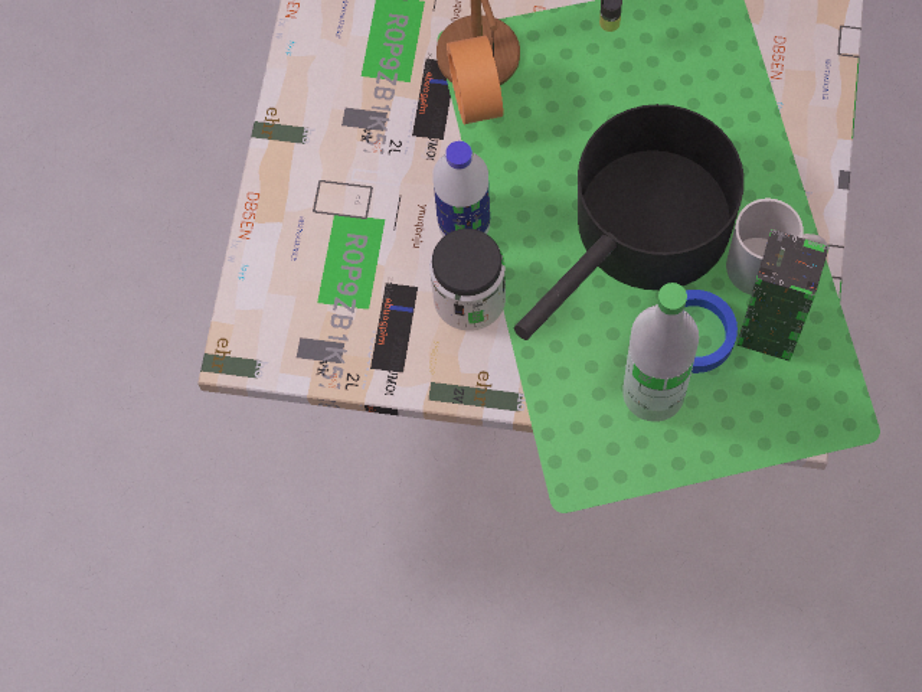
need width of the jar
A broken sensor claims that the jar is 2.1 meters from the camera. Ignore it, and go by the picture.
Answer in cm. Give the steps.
Distance ≈ 209.5 cm
Edges: (431, 278), (504, 278)
Apparent size = 504 - 431 = 73 px
Focal length ≈ 1800 px
Real size = distance · apparent size / focal length = 209.5 · 73 / 1800 = 8.5 cm
